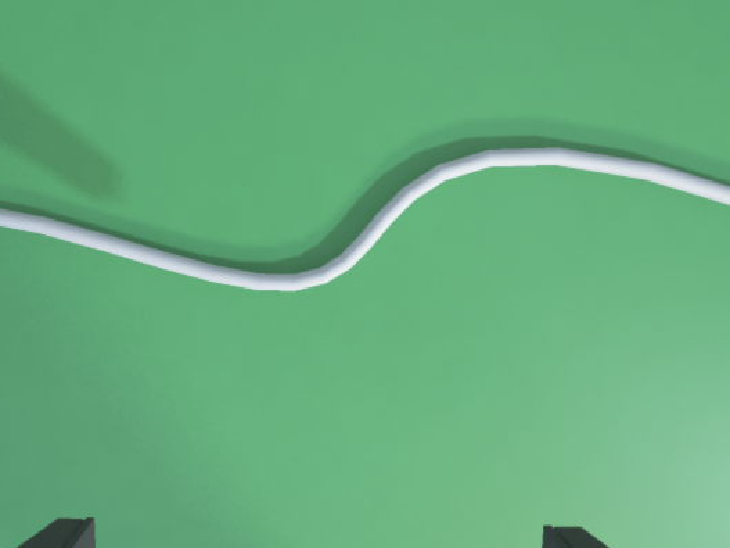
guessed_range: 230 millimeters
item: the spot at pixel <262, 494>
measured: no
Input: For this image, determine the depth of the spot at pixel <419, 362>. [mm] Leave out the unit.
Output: 189
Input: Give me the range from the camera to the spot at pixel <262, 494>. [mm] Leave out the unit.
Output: 191
